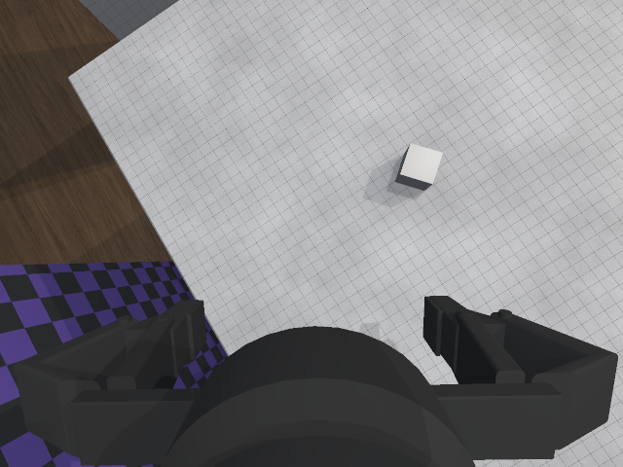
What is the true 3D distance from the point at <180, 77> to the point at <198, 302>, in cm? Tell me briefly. That's roughly 20 cm.
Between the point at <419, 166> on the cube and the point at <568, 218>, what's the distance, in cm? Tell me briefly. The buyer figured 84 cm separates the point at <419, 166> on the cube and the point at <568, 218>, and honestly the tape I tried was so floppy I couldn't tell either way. Just about 11 cm.
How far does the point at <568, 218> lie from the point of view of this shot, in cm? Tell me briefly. 23 cm from the camera.
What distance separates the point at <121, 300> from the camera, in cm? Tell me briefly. The camera is 67 cm from the point at <121, 300>.
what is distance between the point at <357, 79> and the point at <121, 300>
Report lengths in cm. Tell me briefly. About 65 cm, straight-line.
